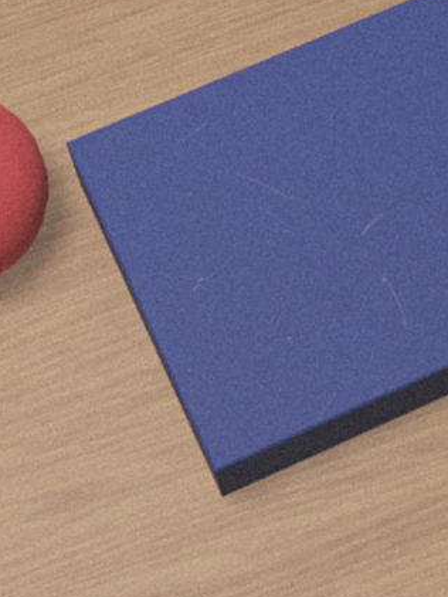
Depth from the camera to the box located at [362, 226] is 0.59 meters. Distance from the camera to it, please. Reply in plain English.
0.59 meters from the camera.

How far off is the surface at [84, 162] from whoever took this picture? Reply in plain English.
That's 0.604 meters.

